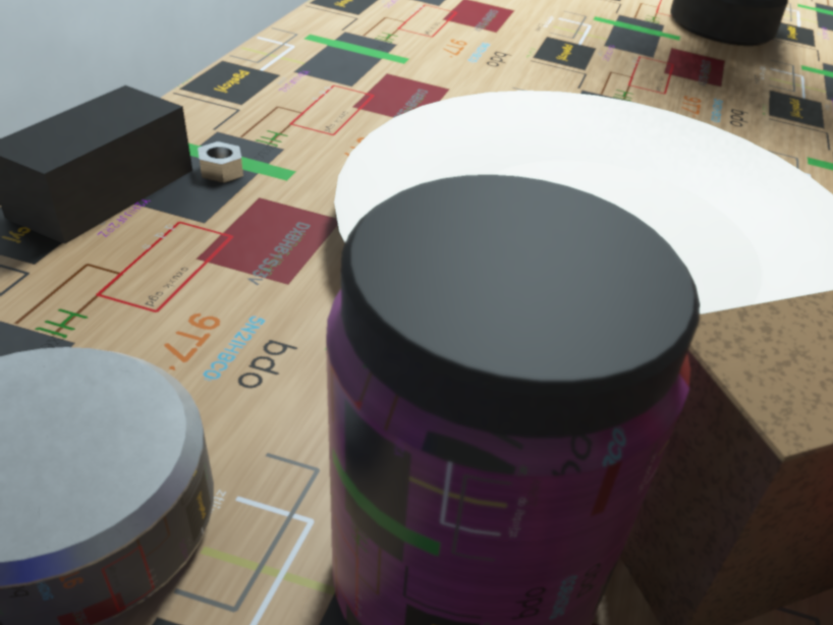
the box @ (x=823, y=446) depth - 18 cm
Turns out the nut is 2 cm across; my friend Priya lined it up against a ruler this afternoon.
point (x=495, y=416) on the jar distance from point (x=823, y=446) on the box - 9 cm
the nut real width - 2 cm
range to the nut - 40 cm
